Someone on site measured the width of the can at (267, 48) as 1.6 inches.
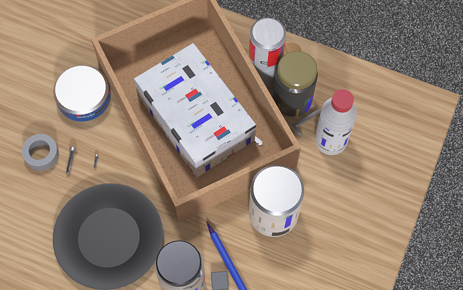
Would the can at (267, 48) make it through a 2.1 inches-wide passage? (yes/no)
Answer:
yes
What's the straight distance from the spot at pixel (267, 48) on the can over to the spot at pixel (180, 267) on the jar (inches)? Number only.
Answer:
10.6
